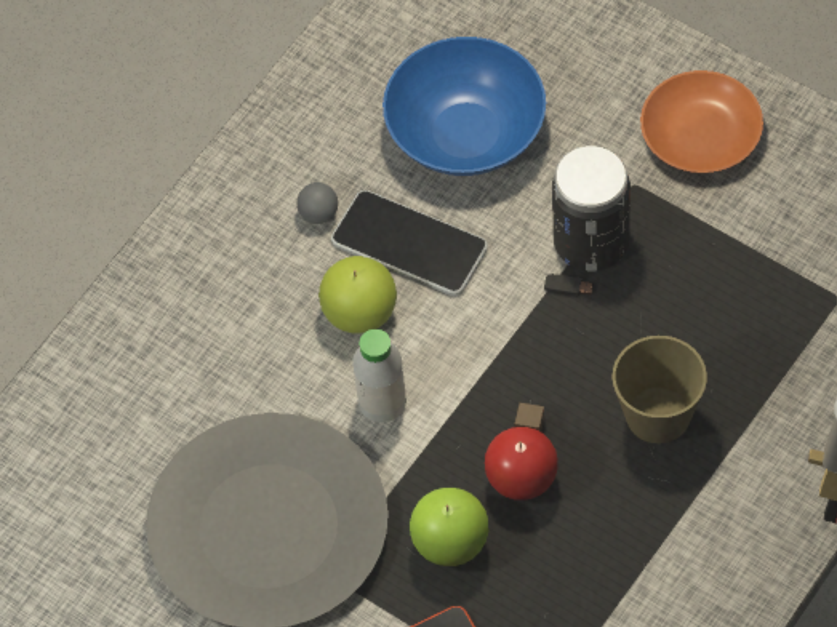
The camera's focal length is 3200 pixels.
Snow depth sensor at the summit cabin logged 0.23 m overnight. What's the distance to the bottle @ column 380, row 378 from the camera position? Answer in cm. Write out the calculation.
True size ≈ 4.5 cm
Opposite edges: (356, 378), (402, 372)
Size in pixels = √((402 − 356)² + (378 − 372)²) = 46 px
Distance from the camera = focal length × true size ÷ size in pixels = 3200 × 4.5 ÷ 46 = 313.0 cm
